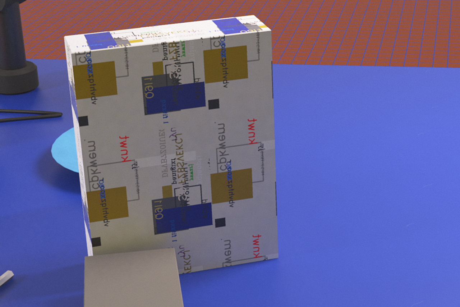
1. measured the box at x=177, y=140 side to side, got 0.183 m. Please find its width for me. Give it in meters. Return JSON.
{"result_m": 0.183}
